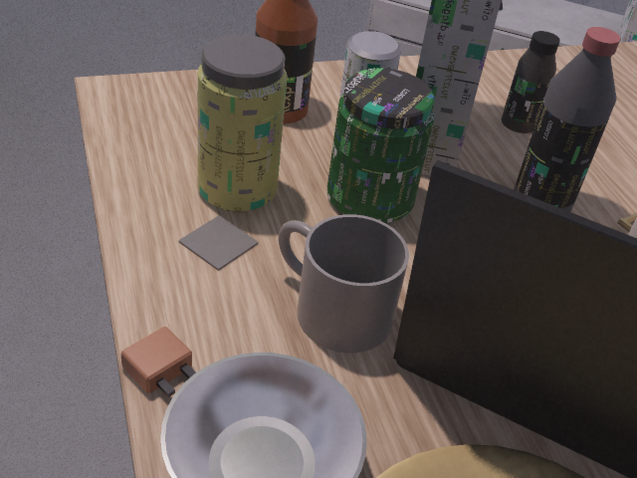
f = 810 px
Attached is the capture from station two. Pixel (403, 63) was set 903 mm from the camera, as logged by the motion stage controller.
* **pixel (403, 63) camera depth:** 903 mm
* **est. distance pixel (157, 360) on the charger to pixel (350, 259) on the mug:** 167 mm
